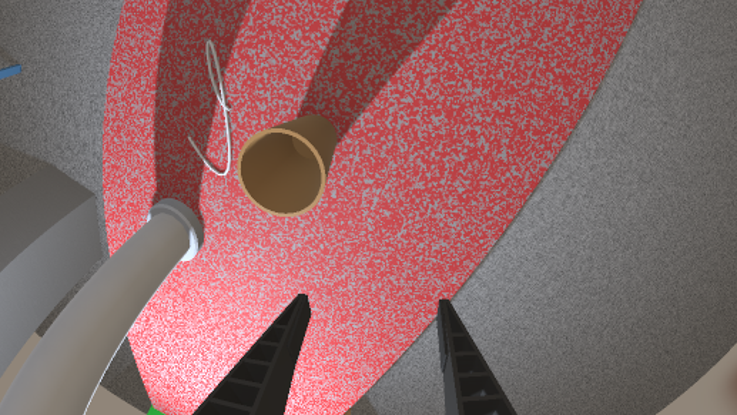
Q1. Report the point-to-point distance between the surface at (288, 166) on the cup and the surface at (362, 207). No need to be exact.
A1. 10cm

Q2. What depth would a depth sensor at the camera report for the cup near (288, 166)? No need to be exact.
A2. 29cm

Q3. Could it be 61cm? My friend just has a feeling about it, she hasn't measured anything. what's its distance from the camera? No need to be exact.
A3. 29cm

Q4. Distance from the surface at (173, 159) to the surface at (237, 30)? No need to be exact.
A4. 17cm

